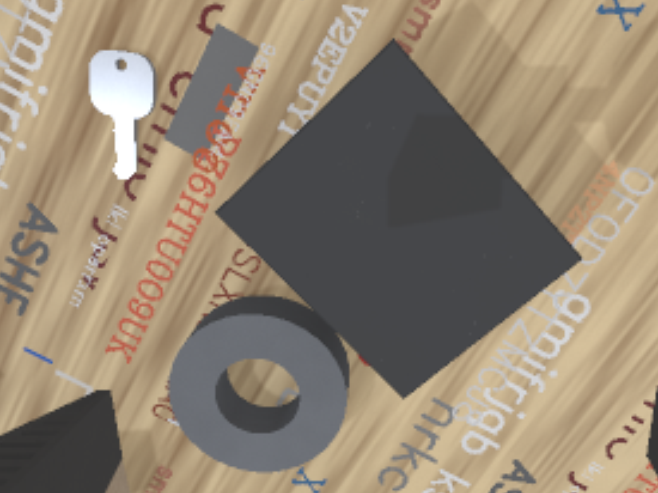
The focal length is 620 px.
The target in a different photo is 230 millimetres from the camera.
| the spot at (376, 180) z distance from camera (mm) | 181 |
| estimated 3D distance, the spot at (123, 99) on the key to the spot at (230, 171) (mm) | 43 |
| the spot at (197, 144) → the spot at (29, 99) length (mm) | 60 |
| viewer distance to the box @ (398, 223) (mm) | 184 |
